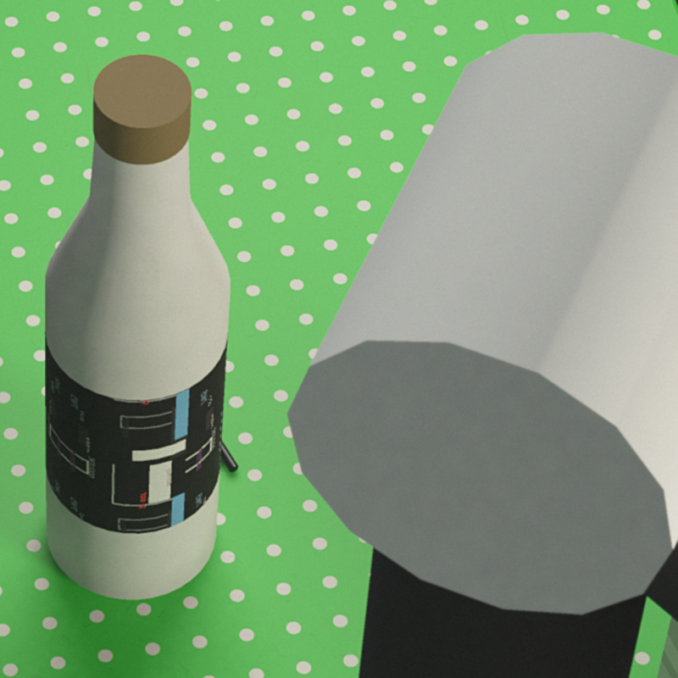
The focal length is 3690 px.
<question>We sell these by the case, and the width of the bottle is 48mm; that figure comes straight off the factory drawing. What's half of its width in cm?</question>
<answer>2.4 centimetres.</answer>
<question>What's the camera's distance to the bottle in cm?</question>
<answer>95.6 centimetres.</answer>
